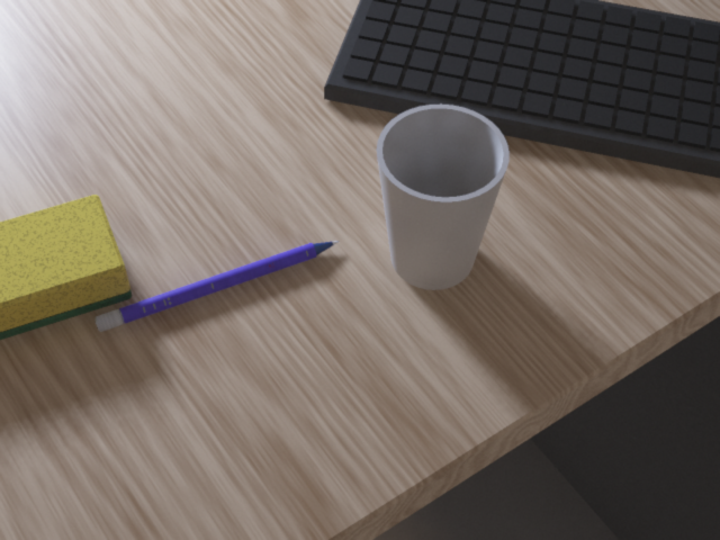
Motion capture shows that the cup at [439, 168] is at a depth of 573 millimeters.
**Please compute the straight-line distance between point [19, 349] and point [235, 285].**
The 3D distance between point [19, 349] and point [235, 285] comes to 108 millimeters.

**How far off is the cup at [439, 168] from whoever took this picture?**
The depth of the cup at [439, 168] is 573 millimeters.

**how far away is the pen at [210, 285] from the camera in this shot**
The distance from the camera to the pen at [210, 285] is 571 millimeters.

